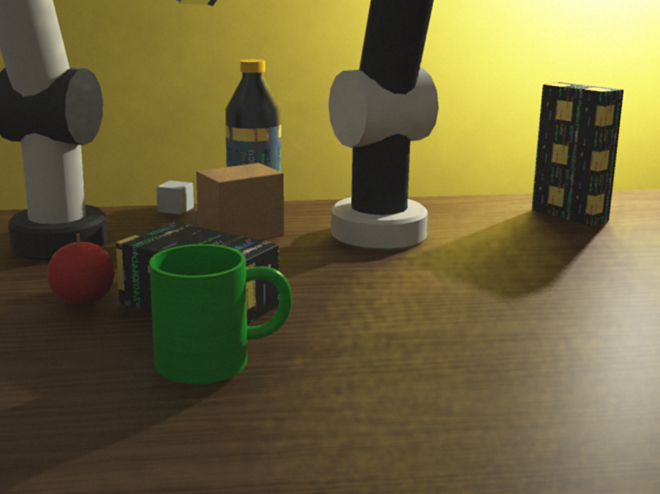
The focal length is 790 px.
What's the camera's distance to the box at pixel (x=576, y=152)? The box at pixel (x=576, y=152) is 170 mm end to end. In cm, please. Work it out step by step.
True size ≈ 17.0 cm (from the question)
Edges: (568, 219), (583, 84)
Size in pixels = sqrt((583 - 568)^2 + (219 - 84)^2) = 136 px
Depth = focal length * true size / size in pixels = 790 * 17.0 / 136 = 98.8 cm
